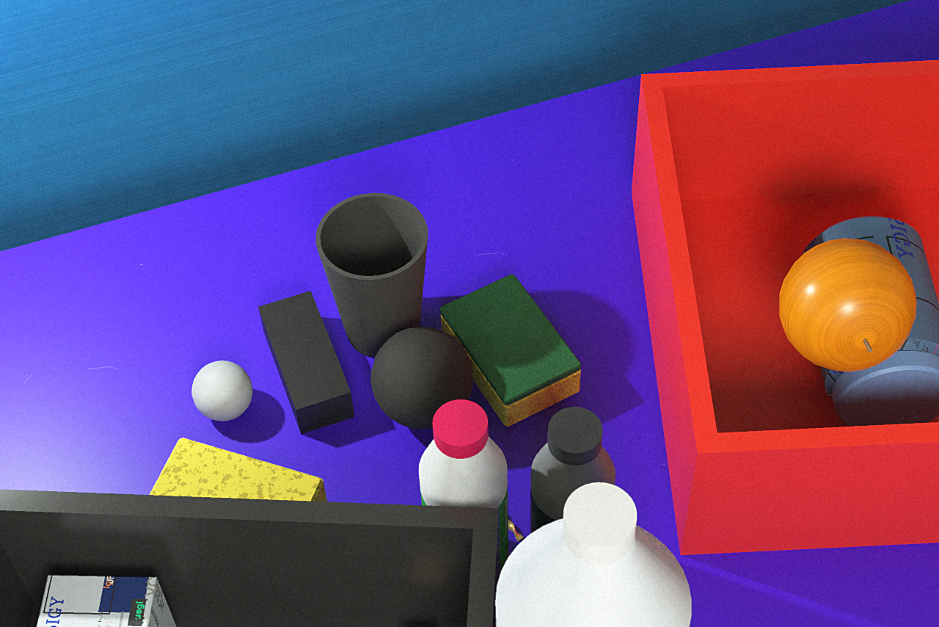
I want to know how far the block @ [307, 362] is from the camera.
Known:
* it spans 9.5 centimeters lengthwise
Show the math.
Physical span = 9.5 cm (as stated)
Opposite edges: (284, 299), (330, 425)
Span in pixels = sqrt((330 - 284)**2 + (425 - 299)**2) = 134 px
Focal length ~ 1570 px
Distance from the camera = focal length * physical span / span in pixels = 1570 * 9.5 / 134 = 111.3 cm
